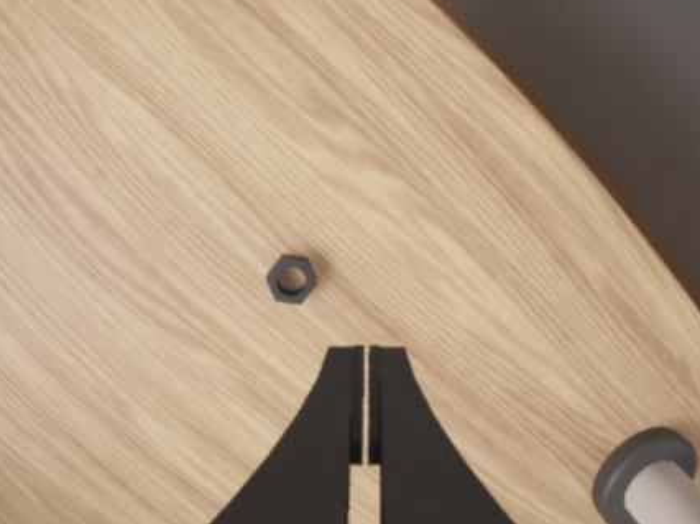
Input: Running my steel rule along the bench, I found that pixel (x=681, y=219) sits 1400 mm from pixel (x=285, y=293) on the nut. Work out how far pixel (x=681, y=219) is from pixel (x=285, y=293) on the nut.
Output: 1400 mm
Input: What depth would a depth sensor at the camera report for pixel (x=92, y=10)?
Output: 359 mm
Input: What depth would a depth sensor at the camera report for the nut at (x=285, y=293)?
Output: 402 mm
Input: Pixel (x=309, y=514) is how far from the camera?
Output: 84 mm
